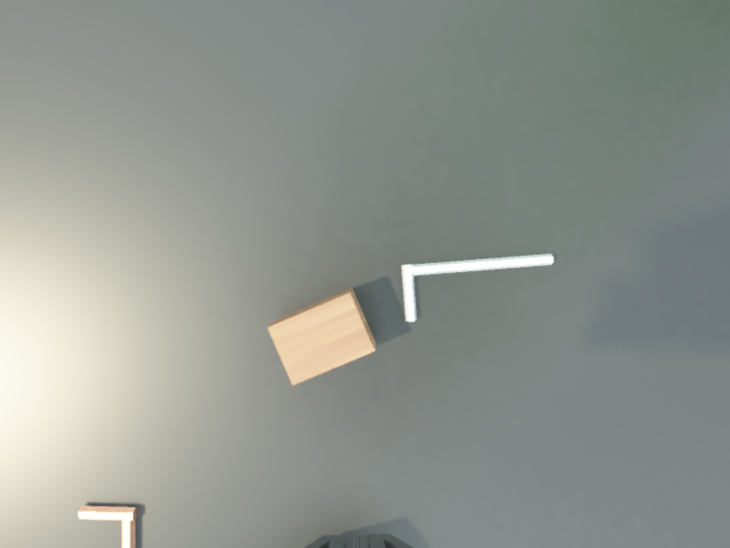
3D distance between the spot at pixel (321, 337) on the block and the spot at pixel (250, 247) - 4.5 centimetres
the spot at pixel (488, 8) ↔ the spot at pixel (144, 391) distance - 18.9 centimetres
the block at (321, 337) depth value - 22.9 centimetres
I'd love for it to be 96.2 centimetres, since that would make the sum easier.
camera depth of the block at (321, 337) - 22.9 centimetres
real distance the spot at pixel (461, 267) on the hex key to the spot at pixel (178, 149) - 11.2 centimetres
